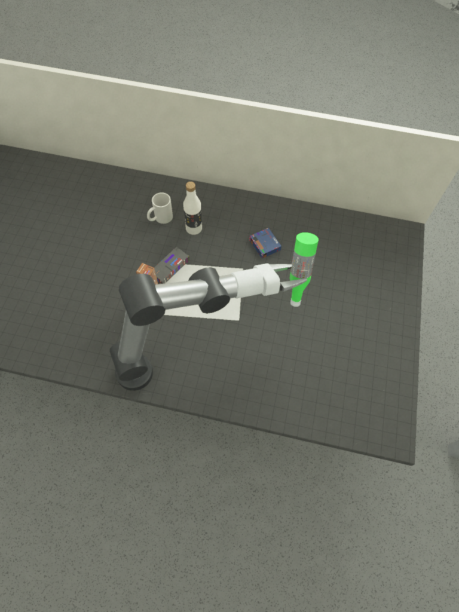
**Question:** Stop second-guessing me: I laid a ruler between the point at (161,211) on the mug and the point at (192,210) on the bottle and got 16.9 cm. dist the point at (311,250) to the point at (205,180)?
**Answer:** Approximately 89.9 cm

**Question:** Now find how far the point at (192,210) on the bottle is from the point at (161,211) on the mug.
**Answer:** 16.9 cm

